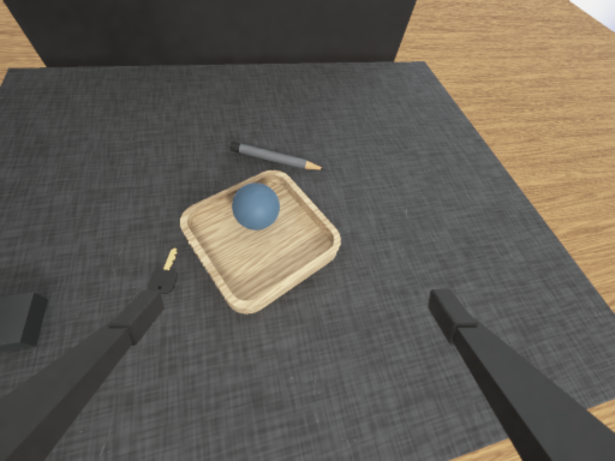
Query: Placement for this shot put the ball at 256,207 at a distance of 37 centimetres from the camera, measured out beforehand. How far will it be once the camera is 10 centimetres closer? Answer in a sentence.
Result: That would be 27 centimetres.
